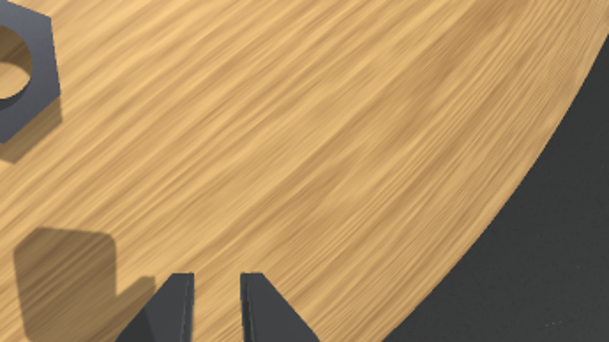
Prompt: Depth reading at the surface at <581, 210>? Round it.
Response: It's about 0.51 metres away.

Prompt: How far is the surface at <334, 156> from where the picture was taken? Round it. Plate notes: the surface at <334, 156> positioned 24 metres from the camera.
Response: I think there's been a mix-up: it looks like 0.19 metres, not 24 metres.

